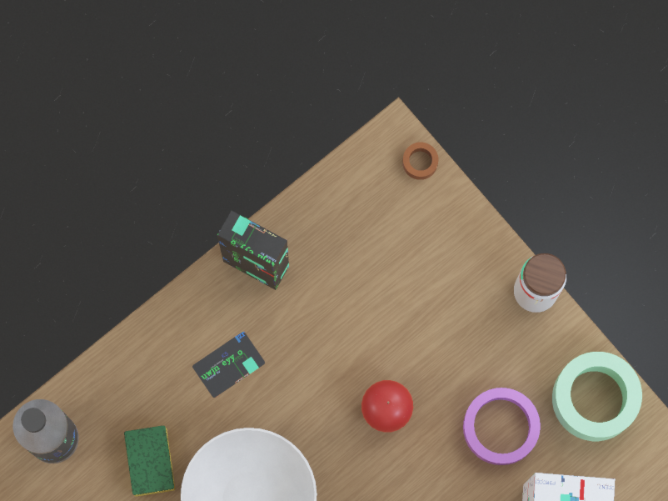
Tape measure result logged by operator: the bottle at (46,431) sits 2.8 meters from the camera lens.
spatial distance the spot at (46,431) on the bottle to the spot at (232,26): 1.46 meters
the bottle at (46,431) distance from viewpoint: 2.8 meters
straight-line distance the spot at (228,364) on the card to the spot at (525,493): 0.44 meters
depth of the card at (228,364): 3 meters
